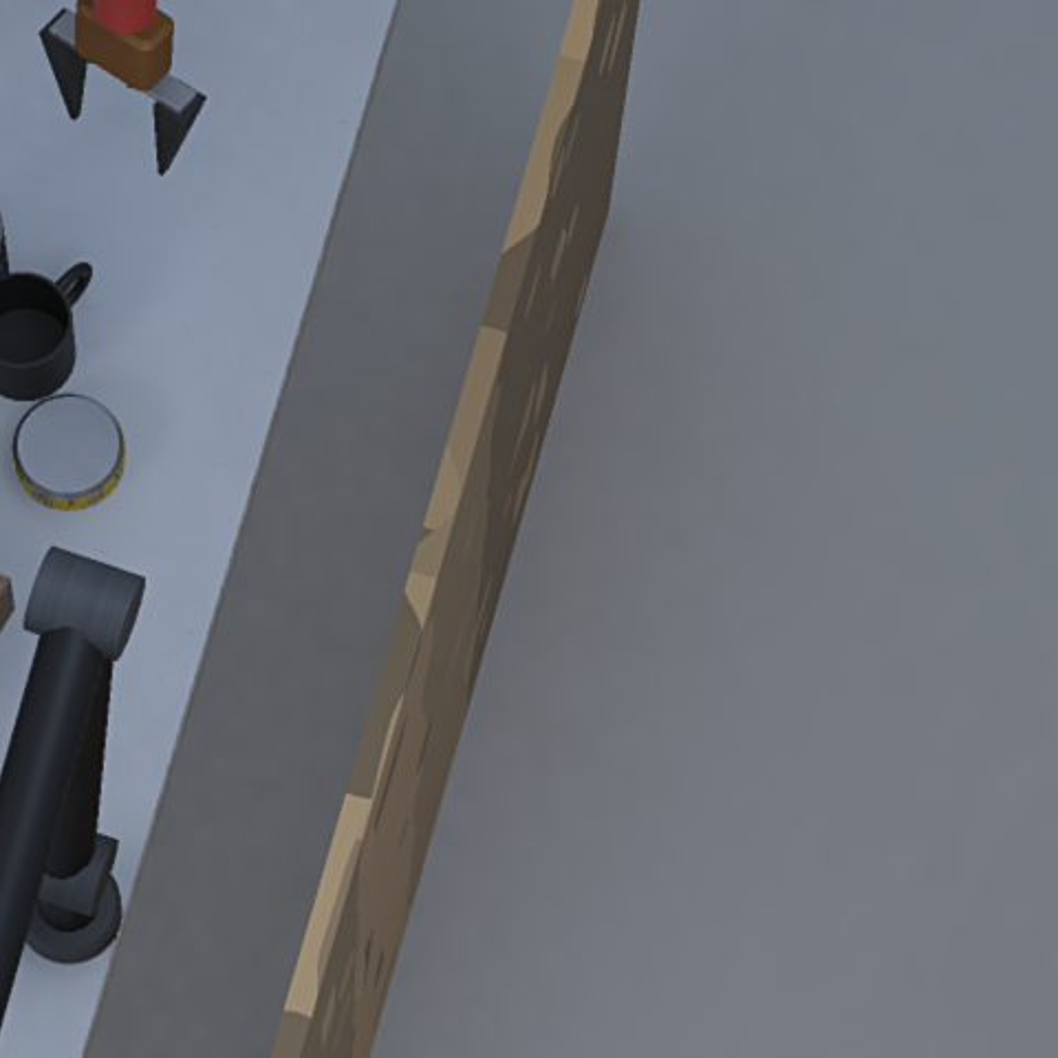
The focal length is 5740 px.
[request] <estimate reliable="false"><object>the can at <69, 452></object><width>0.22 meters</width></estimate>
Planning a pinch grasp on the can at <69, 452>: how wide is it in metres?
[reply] 0.08 meters
